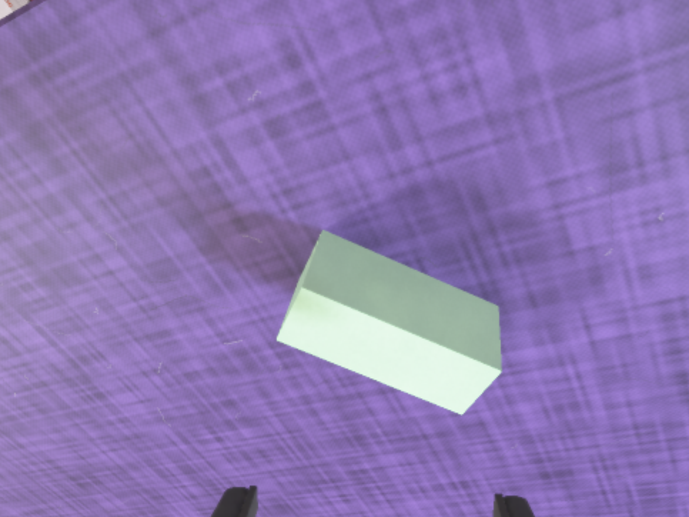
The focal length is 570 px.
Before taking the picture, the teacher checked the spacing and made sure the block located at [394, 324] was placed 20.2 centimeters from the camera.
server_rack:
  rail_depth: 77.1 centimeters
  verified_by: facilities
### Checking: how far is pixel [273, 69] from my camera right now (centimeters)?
approx. 18.9 centimeters

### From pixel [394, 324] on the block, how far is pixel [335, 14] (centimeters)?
approx. 10.4 centimeters

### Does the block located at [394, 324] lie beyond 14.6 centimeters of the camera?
yes

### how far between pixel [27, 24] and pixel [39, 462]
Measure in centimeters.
approx. 29.2 centimeters

